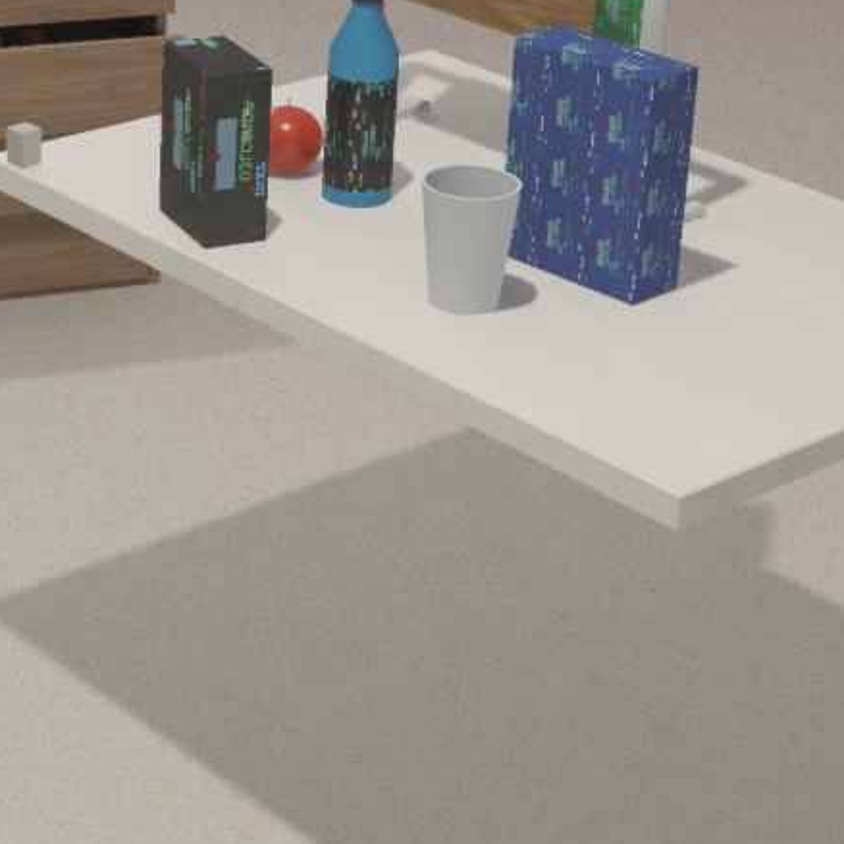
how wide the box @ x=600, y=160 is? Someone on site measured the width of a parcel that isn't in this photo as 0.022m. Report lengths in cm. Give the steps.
Distance from the camera ≈ 226.9 cm
Opposite edges: (507, 156), (687, 174)
Span in the image = √((687 - 507)² + (174 - 156)²) = 181 px
Focal length ≈ 2660 px
Real span = distance from the camera × span in the image / focal length = 226.9 × 181 / 2660 = 15.4 cm
